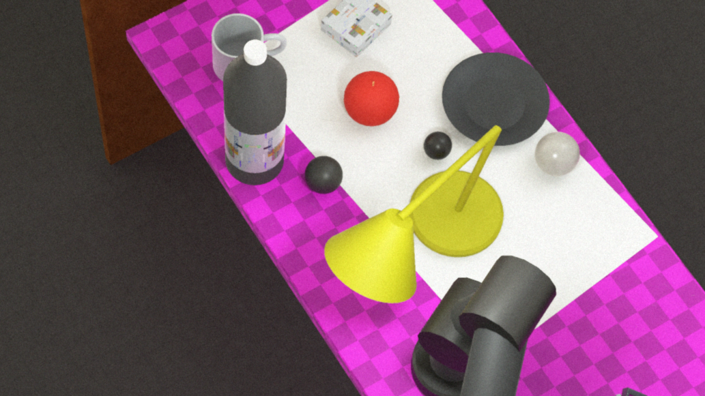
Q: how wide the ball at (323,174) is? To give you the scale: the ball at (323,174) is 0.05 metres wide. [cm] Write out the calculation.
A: True size ≈ 5.0 cm (given)
Answer: 5.0 cm
